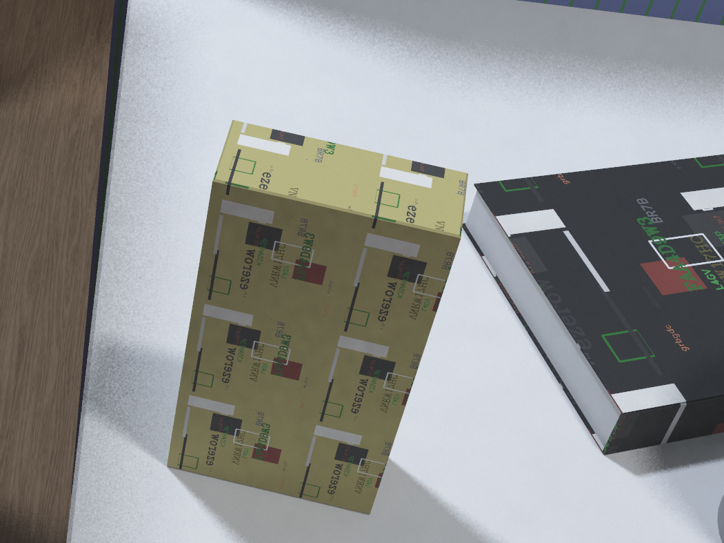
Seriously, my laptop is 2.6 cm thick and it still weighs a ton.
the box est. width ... 9.5 cm
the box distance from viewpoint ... 57 cm
